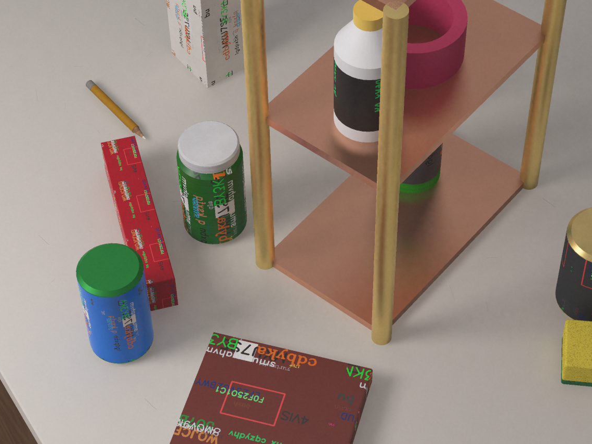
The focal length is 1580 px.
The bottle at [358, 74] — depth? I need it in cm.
141
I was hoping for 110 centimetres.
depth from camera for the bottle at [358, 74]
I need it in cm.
141
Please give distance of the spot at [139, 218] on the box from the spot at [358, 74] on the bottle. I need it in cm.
36
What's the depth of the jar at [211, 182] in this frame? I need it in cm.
162
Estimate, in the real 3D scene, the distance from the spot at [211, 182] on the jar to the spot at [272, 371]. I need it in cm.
21
